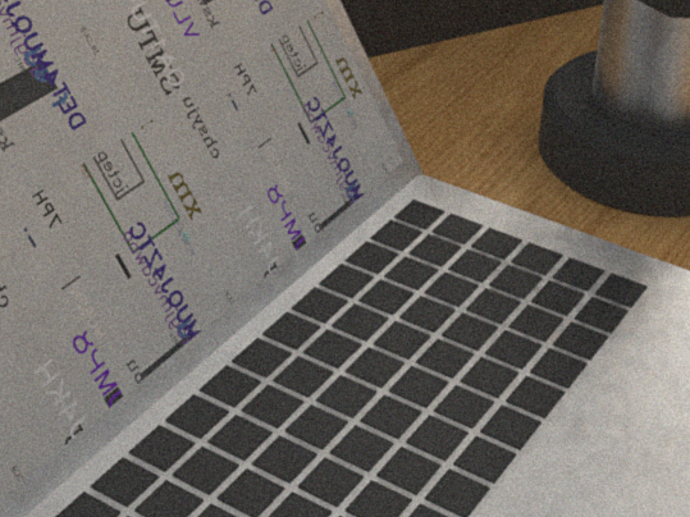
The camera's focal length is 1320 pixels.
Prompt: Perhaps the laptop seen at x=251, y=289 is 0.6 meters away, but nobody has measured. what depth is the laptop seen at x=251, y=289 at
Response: 0.515 meters.

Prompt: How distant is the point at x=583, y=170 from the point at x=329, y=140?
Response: 0.12 meters.

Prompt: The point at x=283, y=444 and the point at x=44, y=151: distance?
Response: 0.13 meters.

